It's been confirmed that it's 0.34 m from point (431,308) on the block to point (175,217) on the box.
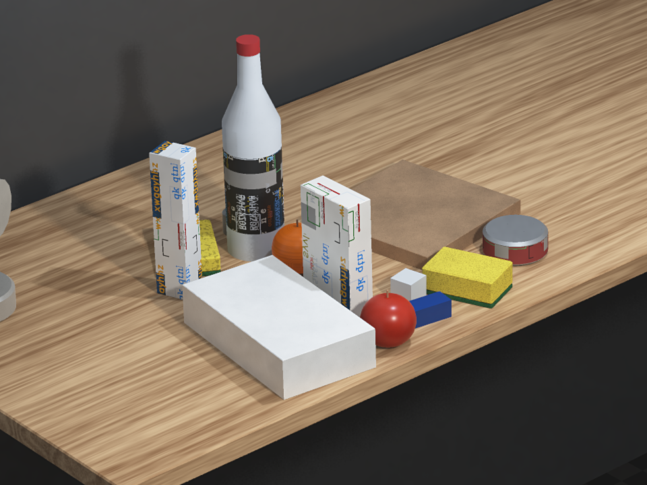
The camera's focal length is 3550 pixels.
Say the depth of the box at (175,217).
about 4.44 m

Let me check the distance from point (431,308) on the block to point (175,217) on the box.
0.34 m

